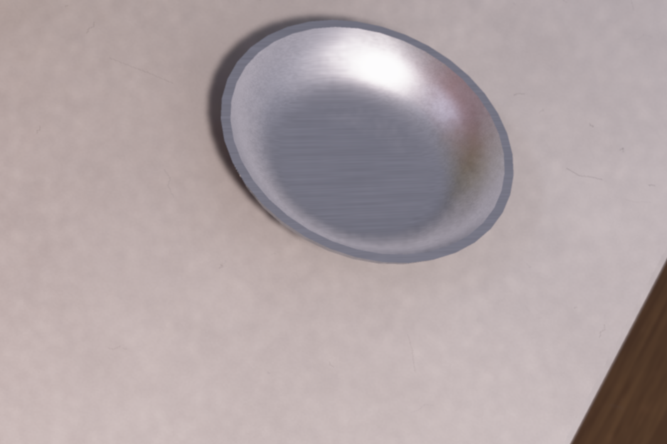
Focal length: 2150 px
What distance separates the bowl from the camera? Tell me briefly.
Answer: Approximately 683 mm.
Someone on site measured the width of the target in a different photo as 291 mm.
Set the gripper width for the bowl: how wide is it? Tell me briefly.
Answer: roughly 94 mm
